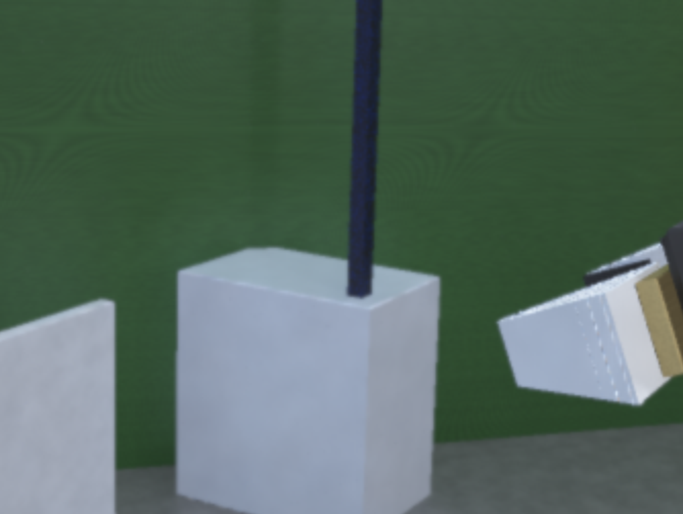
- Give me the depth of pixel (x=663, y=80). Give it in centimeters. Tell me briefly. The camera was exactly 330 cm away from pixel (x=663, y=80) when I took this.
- Depth: 330 cm.
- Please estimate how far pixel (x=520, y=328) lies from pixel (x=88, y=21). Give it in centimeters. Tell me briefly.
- Straight line: 273 cm.
